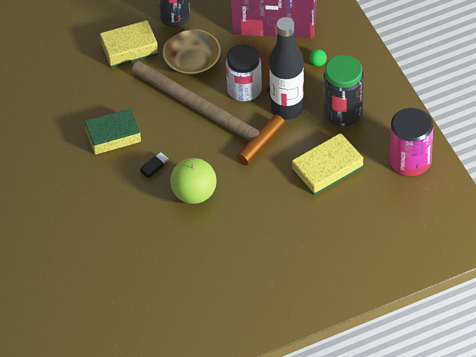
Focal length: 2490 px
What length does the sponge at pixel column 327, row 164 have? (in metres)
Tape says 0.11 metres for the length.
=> 0.11 metres.
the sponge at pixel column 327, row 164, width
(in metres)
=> 0.07 metres wide.
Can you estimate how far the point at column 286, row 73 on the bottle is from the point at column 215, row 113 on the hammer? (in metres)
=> It comes to 0.16 metres.
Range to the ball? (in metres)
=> The camera is 4.43 metres from the ball.
